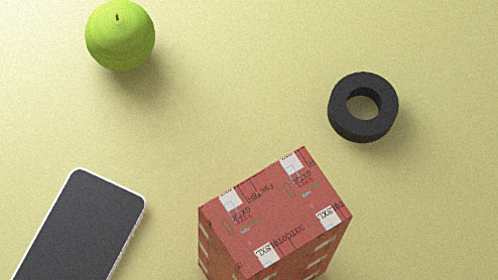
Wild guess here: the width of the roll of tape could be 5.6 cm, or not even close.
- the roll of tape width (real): 6.1 cm
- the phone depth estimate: 86.2 cm
